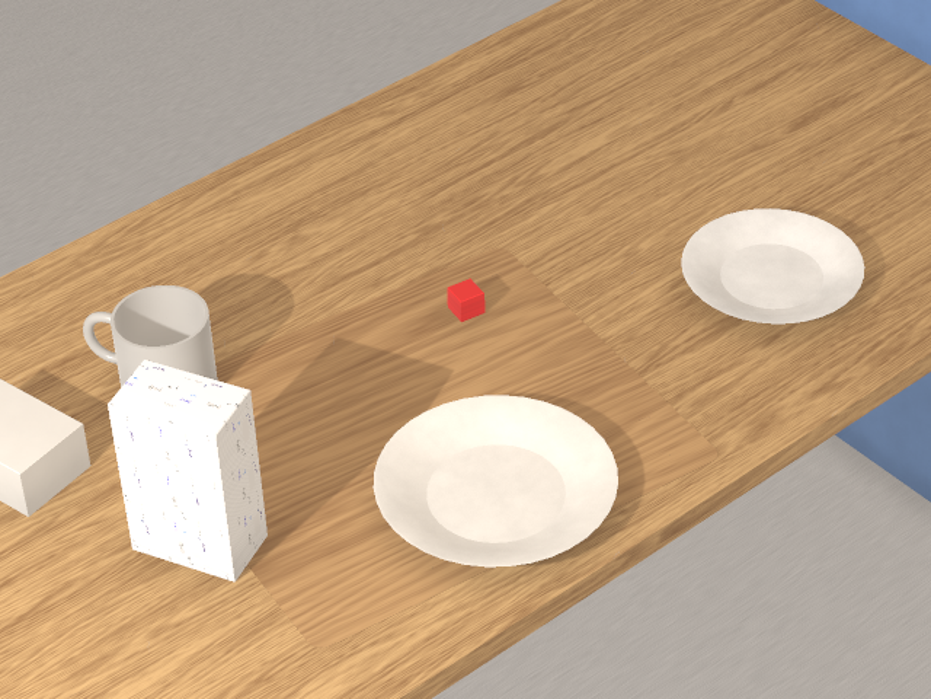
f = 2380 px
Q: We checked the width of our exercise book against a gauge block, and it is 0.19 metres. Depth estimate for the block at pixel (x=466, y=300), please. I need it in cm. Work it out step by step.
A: Actual span ≈ 3.7 cm
Edge pixels: (448, 307), (483, 293)
Span in pixels = √((483 − 448)² + (307 − 293)²) = 38 px
Distance from the camera = focal length × actual span ÷ span in pixels = 2380 × 3.7 ÷ 38 = 231.7 cm
